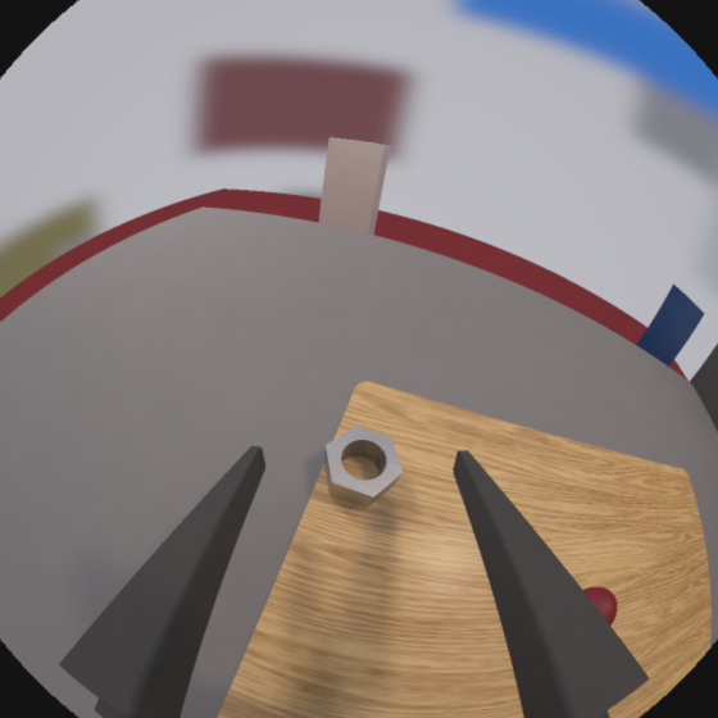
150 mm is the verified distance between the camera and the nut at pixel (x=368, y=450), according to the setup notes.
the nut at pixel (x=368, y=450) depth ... 150 mm
